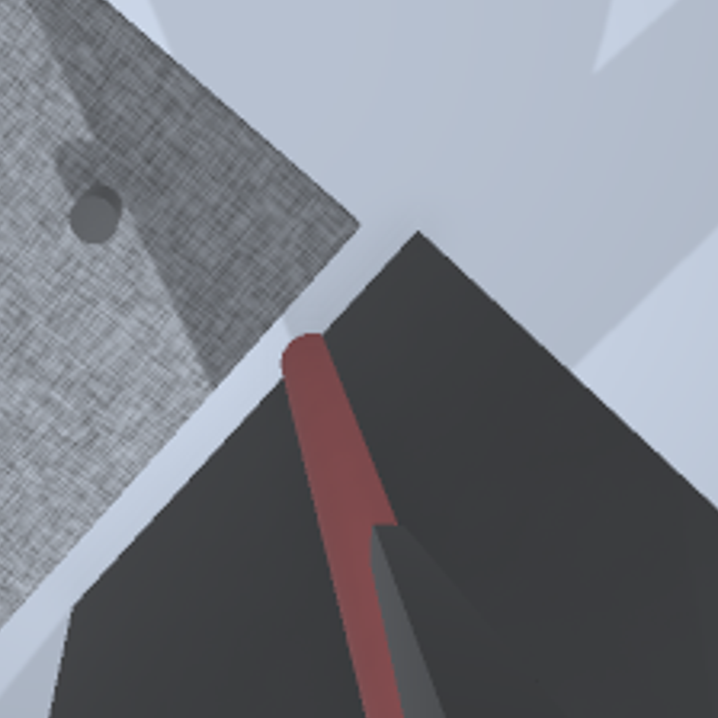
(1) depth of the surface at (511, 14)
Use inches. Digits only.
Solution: 48
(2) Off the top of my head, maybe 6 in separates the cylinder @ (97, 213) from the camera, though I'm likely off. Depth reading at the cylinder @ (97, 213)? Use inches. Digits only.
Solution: 16
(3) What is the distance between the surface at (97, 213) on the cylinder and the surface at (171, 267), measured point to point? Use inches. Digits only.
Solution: 2
